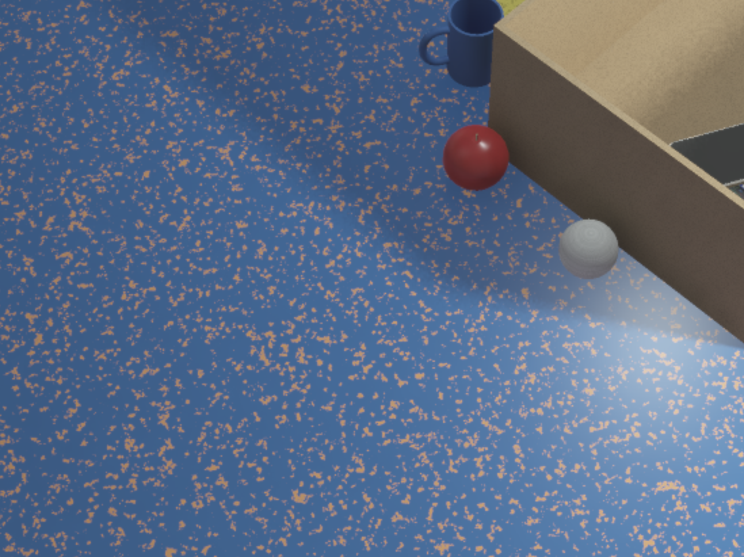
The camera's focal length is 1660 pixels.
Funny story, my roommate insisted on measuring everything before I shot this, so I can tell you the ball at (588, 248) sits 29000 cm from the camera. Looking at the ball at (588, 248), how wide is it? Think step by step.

29000 cm can't be right, so I'll go by the picture.
Distance ~ 182.3 cm
Edges: (559, 249), (617, 249)
Apparent size = 617 - 559 = 58 px
Physical size = distance * apparent size / focal length = 182.3 * 58 / 1660 = 6.4 cm
